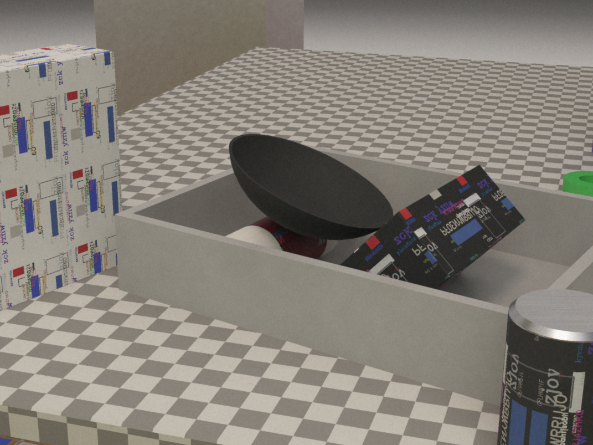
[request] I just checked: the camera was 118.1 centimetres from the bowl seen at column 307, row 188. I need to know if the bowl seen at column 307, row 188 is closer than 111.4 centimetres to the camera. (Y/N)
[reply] N
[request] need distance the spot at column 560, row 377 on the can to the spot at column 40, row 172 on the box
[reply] 59.8 centimetres
